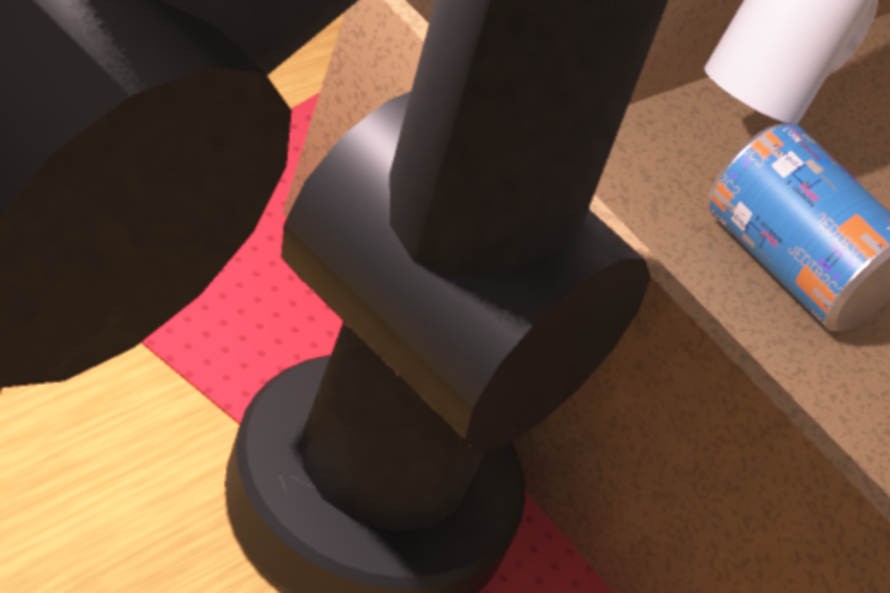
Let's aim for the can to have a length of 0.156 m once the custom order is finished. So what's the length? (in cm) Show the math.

Depth ≈ 114.9 cm
Opposite edges: (738, 149), (888, 299)
Apparent size = √((888 - 738)² + (299 - 149)²) = 212 px
Focal length ≈ 1960 px
Real size = depth · apparent size / focal length = 114.9 · 212 / 1960 = 12.4 cm
